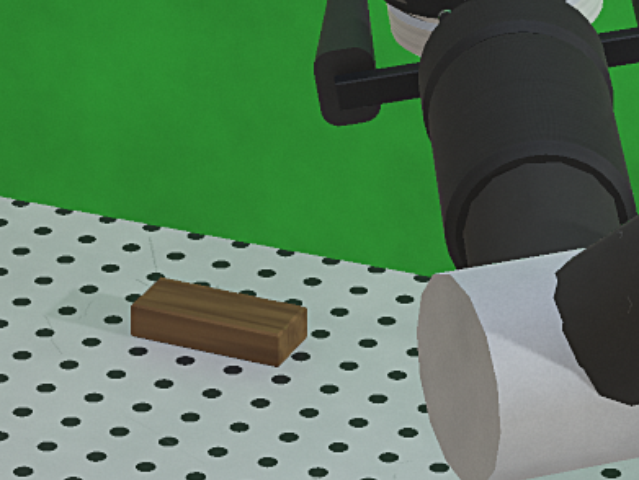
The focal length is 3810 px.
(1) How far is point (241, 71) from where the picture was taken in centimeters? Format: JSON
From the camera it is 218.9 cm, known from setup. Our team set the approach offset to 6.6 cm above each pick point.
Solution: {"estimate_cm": 218.9}
